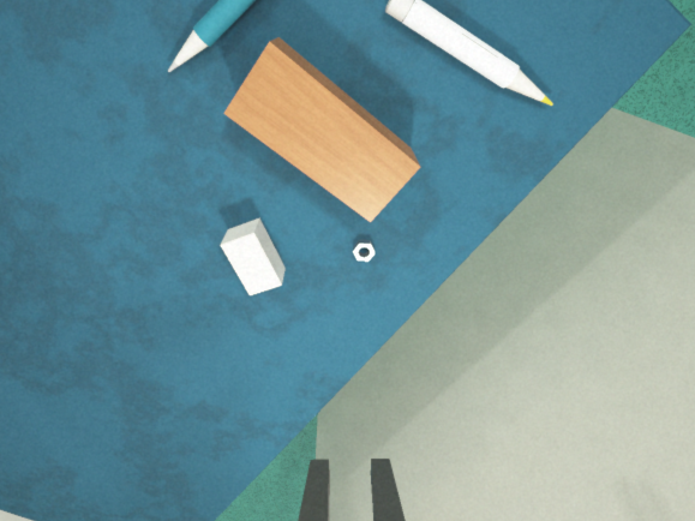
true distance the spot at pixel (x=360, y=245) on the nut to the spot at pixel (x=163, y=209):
16.6cm
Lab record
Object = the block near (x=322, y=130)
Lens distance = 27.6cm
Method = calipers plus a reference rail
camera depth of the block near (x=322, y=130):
27.6cm
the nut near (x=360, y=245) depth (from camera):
35.8cm
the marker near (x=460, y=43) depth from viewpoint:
28cm
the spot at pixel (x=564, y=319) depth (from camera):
57.2cm
